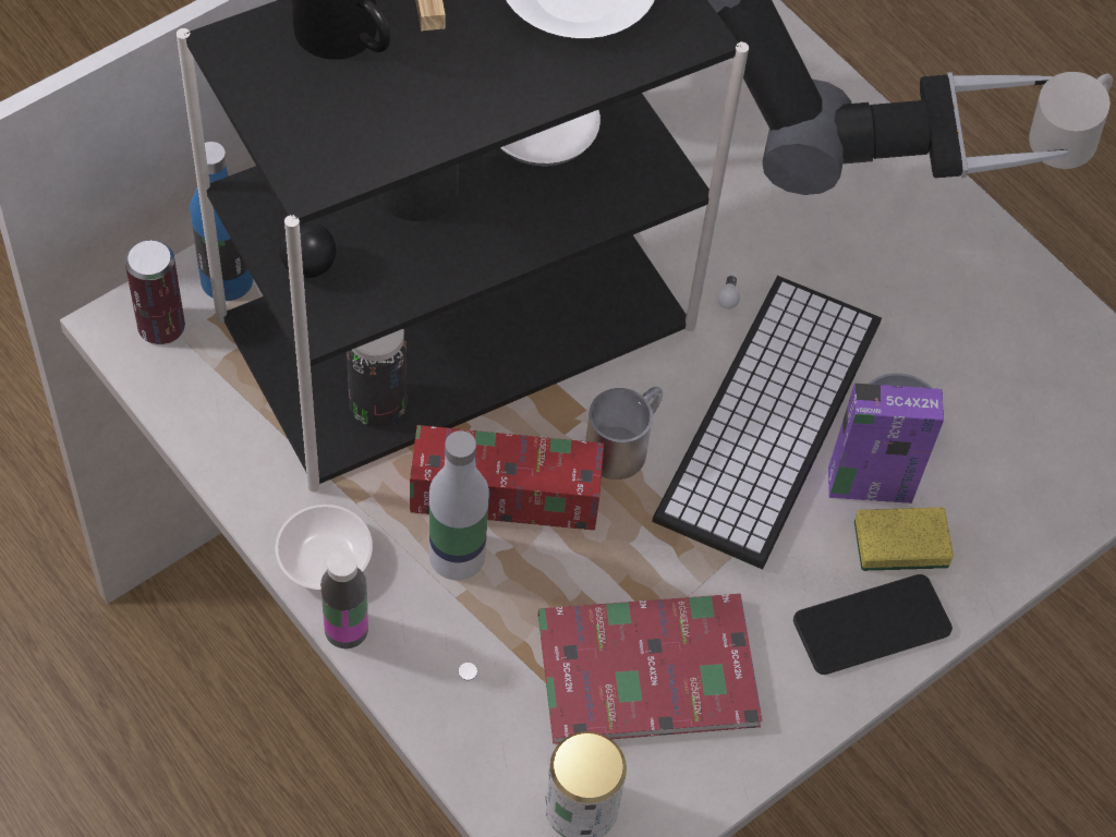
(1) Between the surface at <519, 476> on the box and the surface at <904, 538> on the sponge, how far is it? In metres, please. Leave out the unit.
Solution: 0.42
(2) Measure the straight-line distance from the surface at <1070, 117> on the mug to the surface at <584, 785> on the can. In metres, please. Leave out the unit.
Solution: 0.93
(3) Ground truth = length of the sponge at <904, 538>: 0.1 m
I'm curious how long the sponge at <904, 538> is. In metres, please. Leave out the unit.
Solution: 0.1
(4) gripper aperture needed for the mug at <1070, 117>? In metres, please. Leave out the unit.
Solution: 0.08
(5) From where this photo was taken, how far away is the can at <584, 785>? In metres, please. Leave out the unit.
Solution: 2.09
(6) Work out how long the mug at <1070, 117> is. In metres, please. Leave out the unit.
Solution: 0.11
